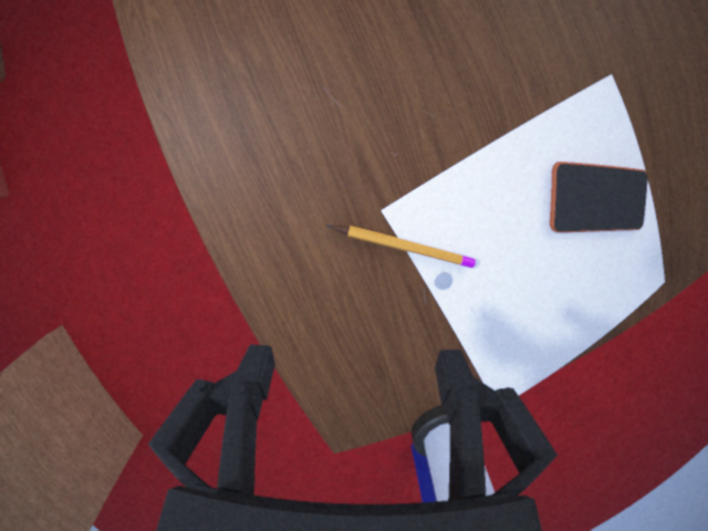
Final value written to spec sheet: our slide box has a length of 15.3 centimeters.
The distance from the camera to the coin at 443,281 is 32.5 centimeters.
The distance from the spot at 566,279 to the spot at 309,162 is 31 centimeters.
